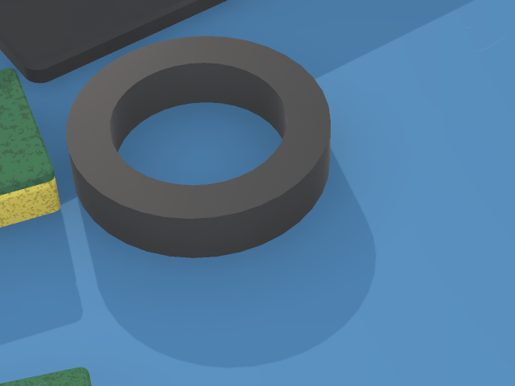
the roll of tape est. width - 11.1 cm
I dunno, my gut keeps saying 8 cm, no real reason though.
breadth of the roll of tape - 11.1 cm
